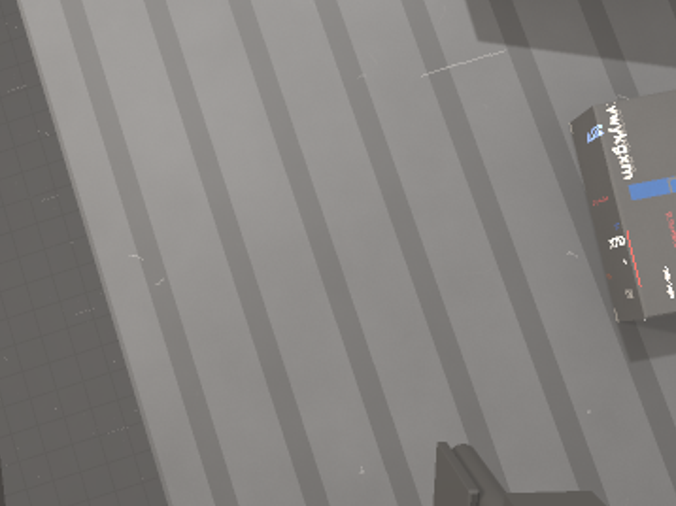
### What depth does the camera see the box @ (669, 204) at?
25.2 centimetres

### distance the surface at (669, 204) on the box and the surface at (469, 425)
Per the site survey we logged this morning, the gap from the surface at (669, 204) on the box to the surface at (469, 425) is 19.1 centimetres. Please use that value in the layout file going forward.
19.1 centimetres

